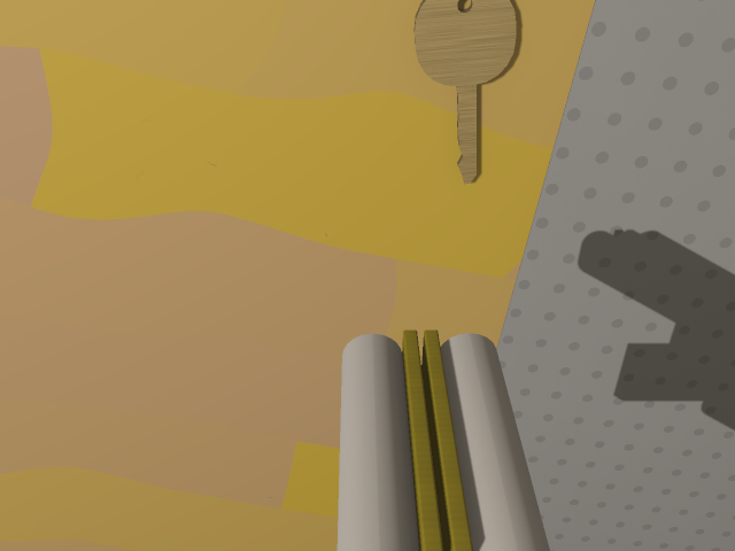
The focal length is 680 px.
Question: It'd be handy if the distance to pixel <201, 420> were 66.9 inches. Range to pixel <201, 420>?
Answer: Roughly 10.8 inches.

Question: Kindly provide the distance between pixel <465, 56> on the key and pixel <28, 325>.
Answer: Roughly 7.1 inches.

